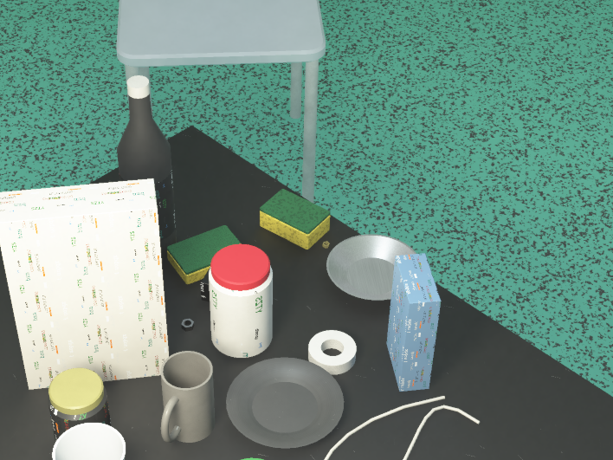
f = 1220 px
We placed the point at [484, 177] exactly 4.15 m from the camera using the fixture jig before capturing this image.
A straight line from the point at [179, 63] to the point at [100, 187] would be 1.52 m long.
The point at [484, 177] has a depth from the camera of 4.15 m.
